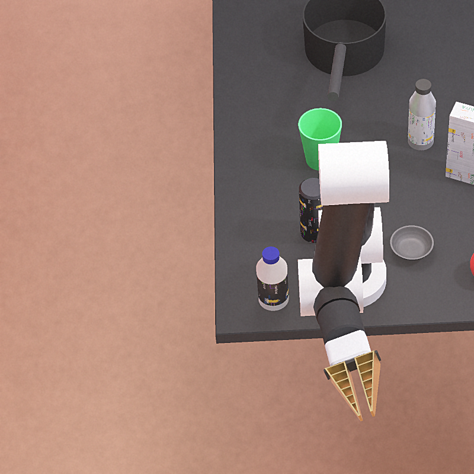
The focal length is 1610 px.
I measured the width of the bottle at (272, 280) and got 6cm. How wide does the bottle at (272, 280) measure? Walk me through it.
Real size = 6.0 cm (your figure)
No estimate is needed, so the answer is 6.0 cm.
